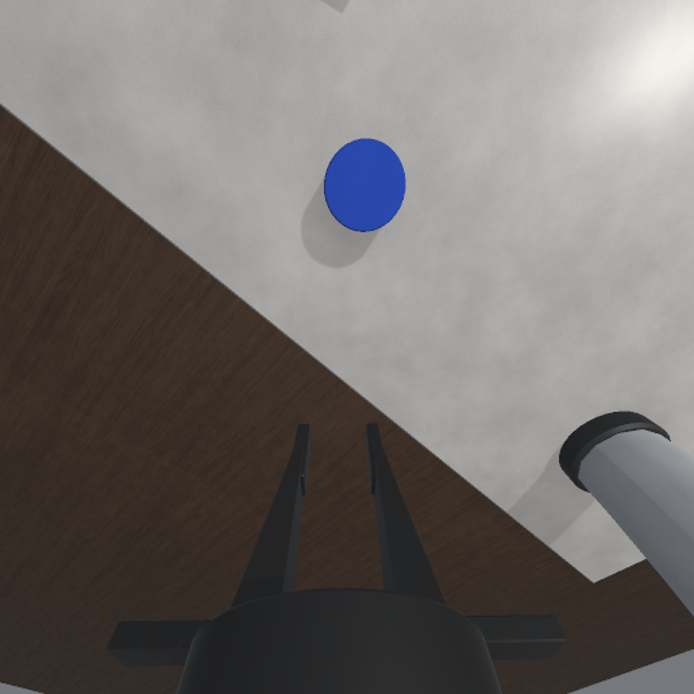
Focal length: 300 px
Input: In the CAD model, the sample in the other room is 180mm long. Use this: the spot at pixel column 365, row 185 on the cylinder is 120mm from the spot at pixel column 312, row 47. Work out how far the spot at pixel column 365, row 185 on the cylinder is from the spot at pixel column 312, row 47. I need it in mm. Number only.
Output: 120
